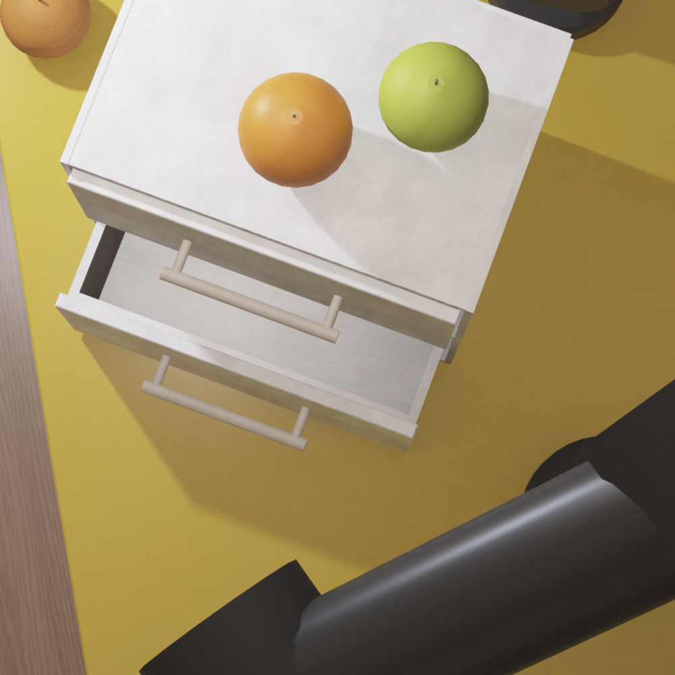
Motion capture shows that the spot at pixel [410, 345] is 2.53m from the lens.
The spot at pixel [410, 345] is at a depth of 2.53m.
